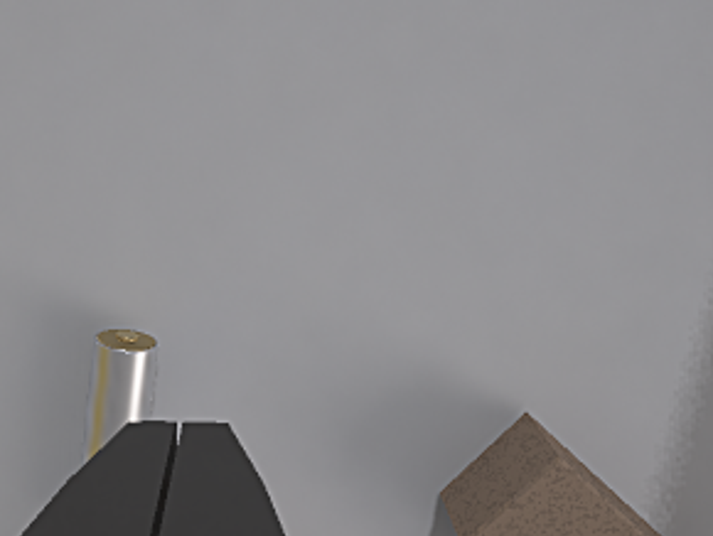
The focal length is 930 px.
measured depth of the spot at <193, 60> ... 194 millimetres
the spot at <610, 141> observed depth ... 209 millimetres
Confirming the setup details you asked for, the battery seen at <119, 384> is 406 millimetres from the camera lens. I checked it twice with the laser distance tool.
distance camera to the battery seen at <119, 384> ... 406 millimetres
